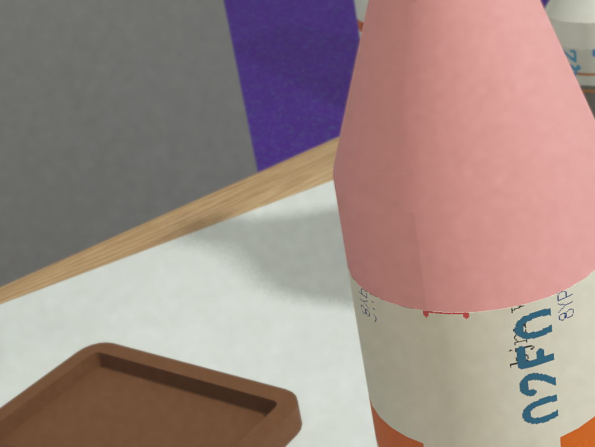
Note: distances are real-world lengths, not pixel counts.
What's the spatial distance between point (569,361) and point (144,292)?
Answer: 307 millimeters
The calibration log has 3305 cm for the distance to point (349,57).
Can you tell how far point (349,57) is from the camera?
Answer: That 3305 cm doesn't fit this picture. I'd estimate 3305 millimeters.
